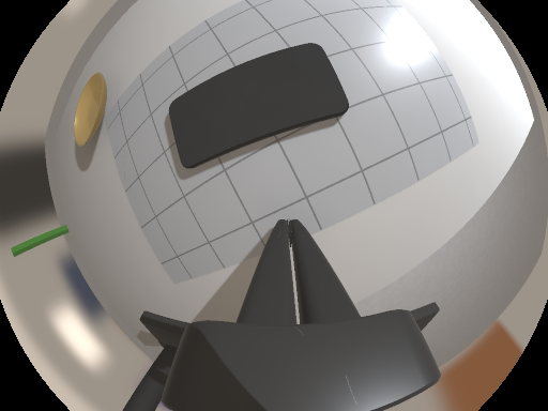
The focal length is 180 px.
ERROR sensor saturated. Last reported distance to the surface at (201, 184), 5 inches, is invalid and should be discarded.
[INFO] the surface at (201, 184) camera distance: 6 inches
